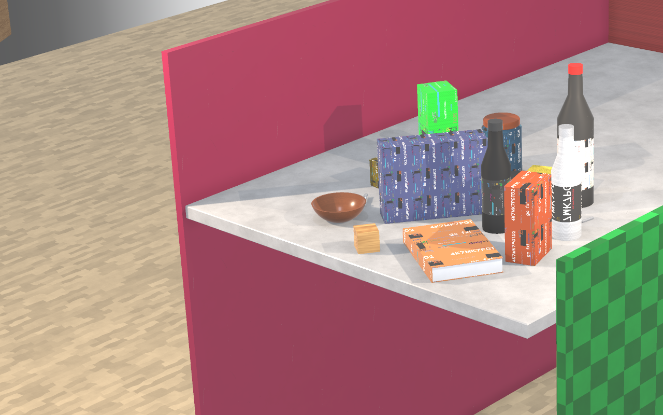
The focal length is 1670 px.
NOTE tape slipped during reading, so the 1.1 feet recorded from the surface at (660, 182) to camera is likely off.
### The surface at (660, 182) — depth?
roughly 11.8 feet

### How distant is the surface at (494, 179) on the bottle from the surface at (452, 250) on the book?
roughly 0.6 feet

